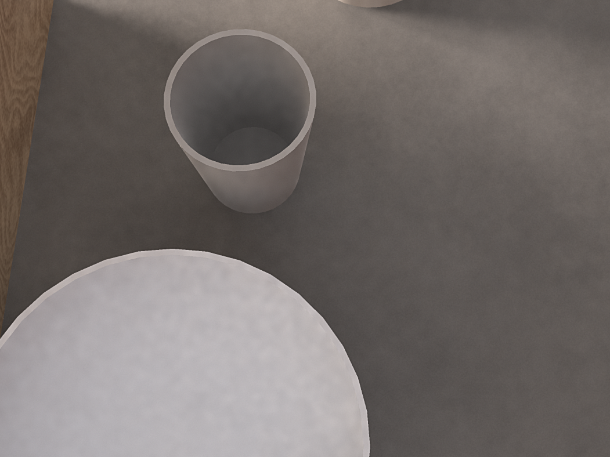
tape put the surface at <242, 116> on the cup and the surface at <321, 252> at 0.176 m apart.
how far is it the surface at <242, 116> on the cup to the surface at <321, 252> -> 0.176 m
